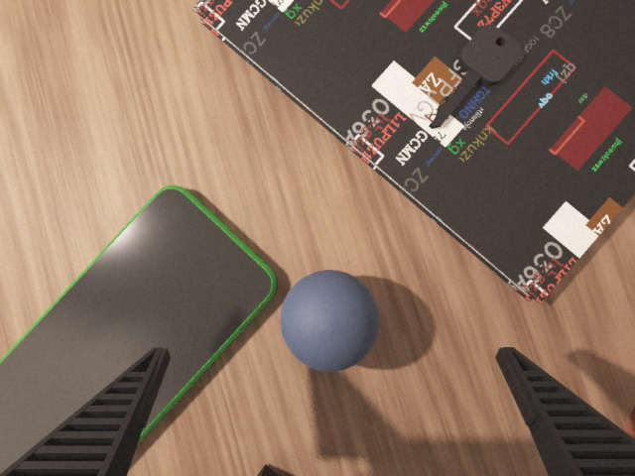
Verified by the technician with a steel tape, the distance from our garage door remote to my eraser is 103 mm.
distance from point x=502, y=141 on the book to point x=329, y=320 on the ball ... 109 mm
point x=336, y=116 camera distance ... 162 mm
